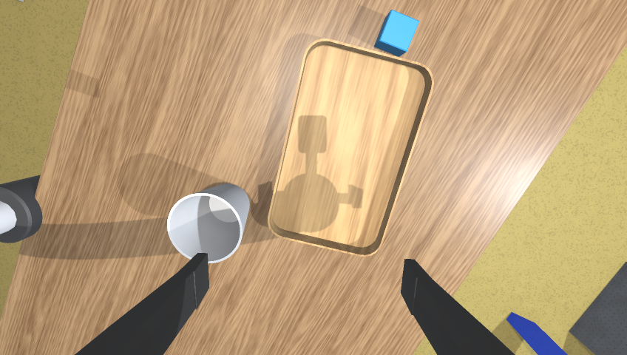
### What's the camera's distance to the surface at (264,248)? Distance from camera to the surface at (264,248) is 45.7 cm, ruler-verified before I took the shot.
45.7 cm

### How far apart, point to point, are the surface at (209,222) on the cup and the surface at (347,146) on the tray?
23 cm

